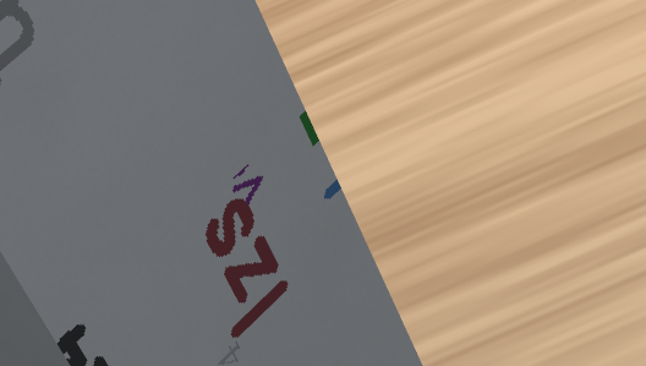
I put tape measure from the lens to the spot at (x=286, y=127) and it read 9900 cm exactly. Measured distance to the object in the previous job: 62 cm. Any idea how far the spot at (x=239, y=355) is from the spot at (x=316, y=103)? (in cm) The distance is about 23.8 cm.
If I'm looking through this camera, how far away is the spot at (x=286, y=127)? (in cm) 9900 cm can't be right. It looks like about 37.4 cm.
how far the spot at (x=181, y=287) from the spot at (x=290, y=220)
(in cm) Just about 2.5 cm.
